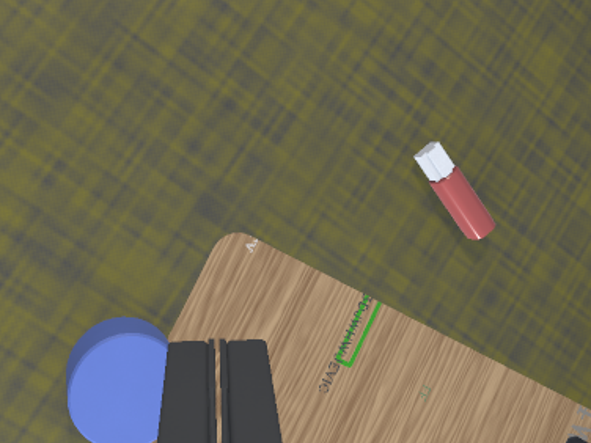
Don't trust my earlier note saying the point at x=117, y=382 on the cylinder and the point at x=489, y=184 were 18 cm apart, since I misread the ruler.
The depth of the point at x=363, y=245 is 32.5 cm.
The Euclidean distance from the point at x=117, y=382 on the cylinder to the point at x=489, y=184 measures 20.4 cm.
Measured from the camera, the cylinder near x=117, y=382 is 26.5 cm away.
